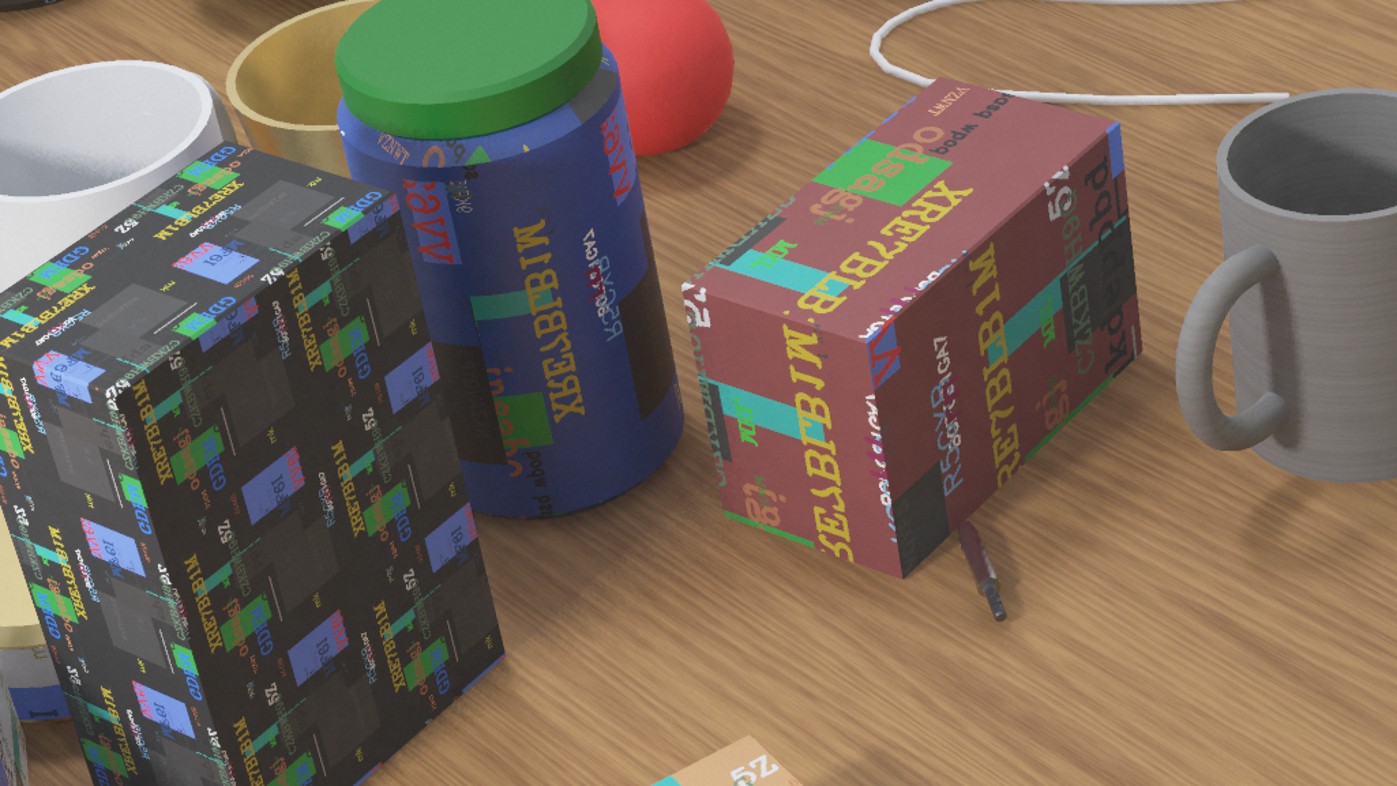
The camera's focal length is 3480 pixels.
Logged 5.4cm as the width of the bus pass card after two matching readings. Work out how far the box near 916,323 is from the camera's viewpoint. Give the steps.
True span ≈ 10.2 cm
Edge pixels: (800, 191), (1042, 444)
Apparent span = √((1042 − 800)² + (444 − 191)²) = 350 px
Distance = focal length × true span ÷ apparent span = 3480 × 10.2 ÷ 350 = 101.4 cm
